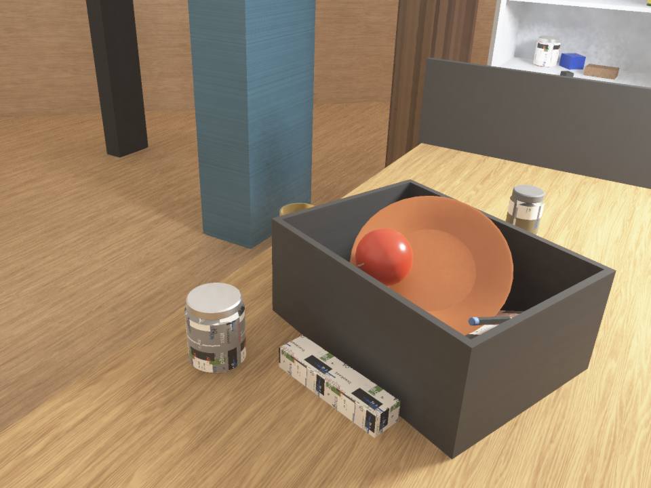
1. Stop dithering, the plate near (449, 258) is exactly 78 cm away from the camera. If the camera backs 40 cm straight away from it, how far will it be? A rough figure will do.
118 cm
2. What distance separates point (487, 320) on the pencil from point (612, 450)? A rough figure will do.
19 cm
